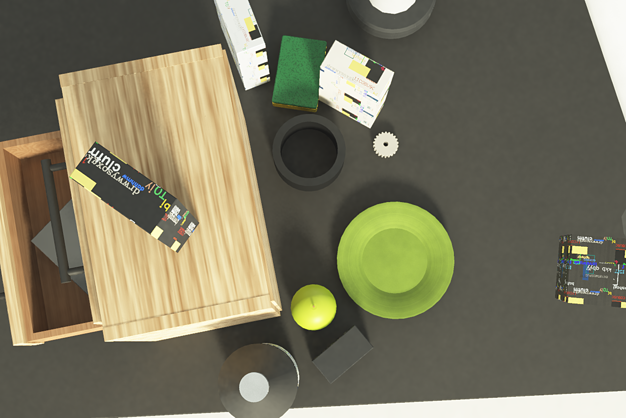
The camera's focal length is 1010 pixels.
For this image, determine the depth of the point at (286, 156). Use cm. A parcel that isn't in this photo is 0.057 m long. 137.7 cm
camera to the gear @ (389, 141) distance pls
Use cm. 137 cm
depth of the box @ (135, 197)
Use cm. 84.9 cm
